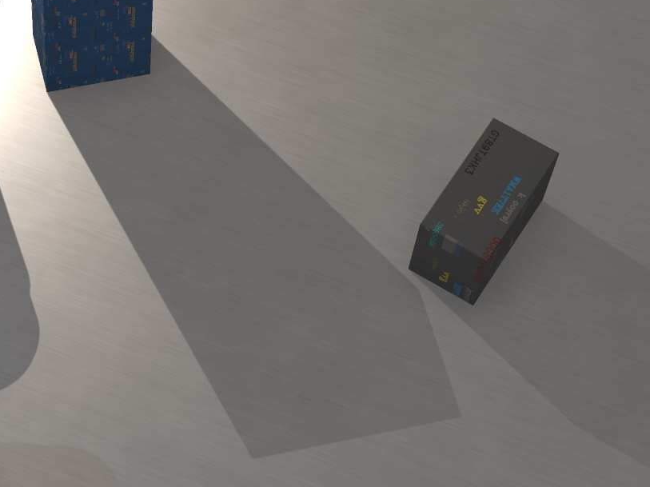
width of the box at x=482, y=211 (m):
0.08
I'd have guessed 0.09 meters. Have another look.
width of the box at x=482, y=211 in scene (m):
0.08
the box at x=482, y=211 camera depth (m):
1.69
